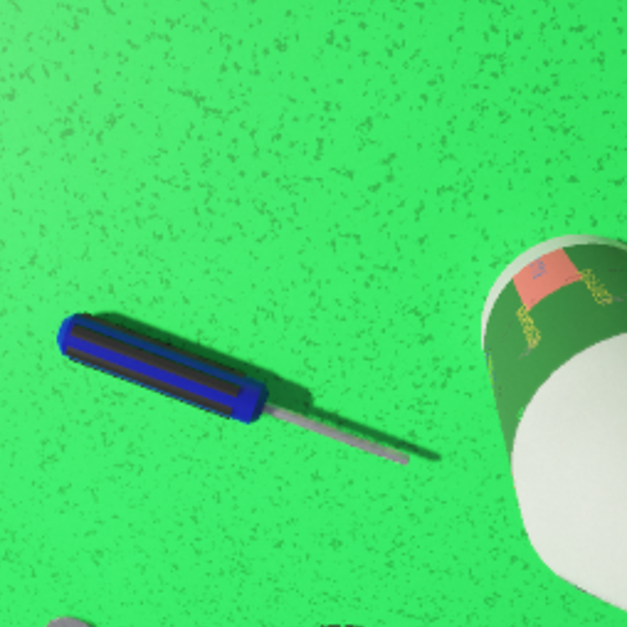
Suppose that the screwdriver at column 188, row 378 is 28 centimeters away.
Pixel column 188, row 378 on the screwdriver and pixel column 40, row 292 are 6.1 centimeters apart.
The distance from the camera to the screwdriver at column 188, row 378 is 28 centimeters.
